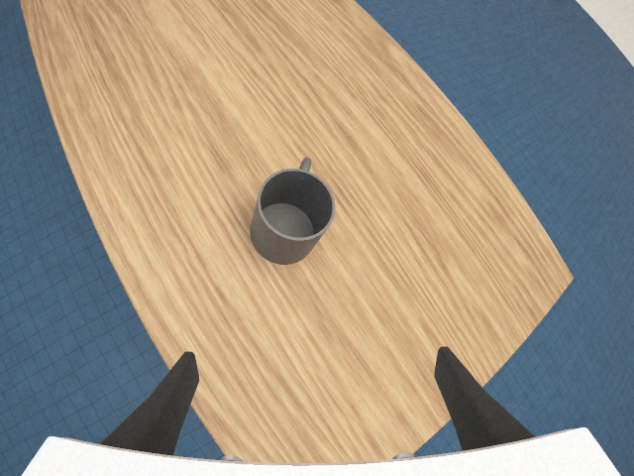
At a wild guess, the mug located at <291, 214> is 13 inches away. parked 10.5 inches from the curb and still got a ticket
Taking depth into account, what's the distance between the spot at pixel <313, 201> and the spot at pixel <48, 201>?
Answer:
45.5 inches.
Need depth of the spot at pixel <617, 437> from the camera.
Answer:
54.3 inches.
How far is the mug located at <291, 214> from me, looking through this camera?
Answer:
19 inches.
